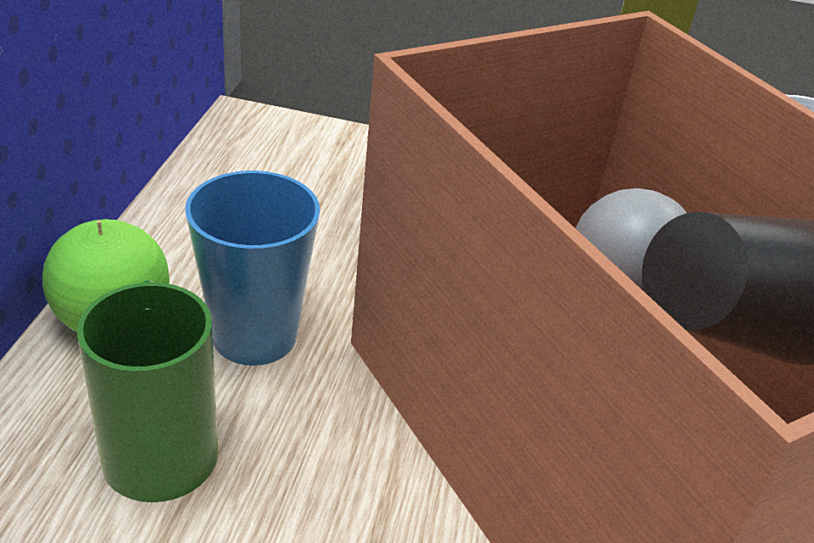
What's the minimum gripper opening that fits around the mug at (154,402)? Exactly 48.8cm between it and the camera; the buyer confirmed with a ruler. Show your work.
Distance from the camera ≈ 48.8 cm (from the question)
Edges: (89, 402), (214, 380)
Span in pixels = √((214 − 89)² + (402 − 380)²) = 127 px
Focal length ≈ 910 px
Physical span = distance from the camera × span in pixels / focal length = 48.8 × 127 / 910 = 6.8 cm
